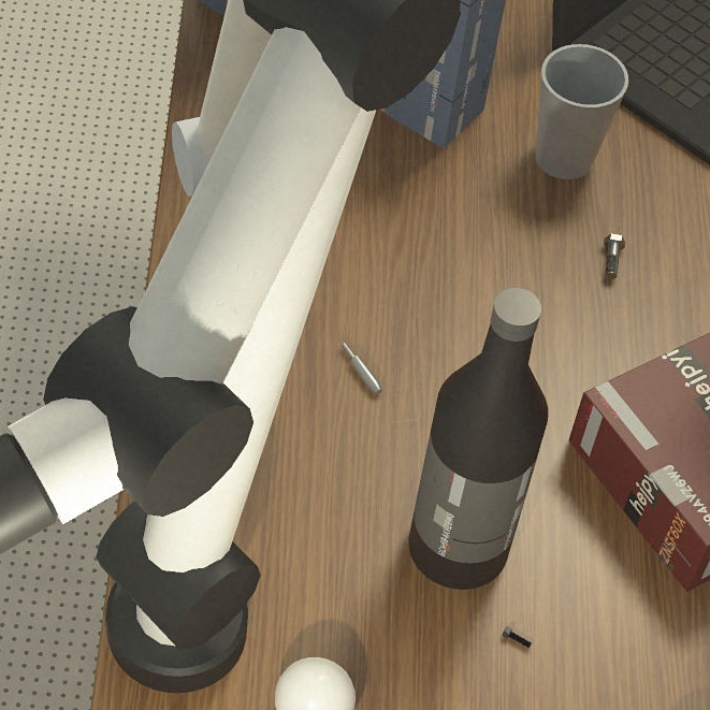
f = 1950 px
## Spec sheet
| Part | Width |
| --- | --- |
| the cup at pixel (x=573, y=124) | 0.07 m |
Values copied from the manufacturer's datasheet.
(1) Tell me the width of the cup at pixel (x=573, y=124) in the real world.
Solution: 0.07 m
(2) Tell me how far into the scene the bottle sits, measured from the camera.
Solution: about 1.45 m
